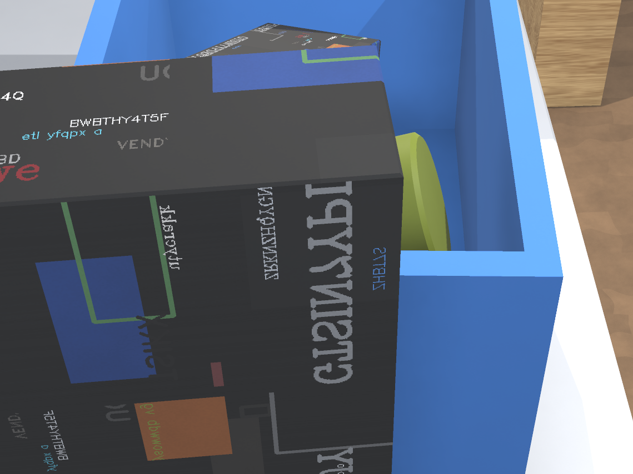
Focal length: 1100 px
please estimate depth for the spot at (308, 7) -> About 651 millimeters
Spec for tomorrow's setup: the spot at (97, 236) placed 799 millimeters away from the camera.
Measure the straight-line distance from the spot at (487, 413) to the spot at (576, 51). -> About 1533 millimeters
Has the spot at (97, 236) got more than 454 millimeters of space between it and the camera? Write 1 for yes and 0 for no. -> 0
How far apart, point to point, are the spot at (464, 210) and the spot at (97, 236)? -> About 388 millimeters
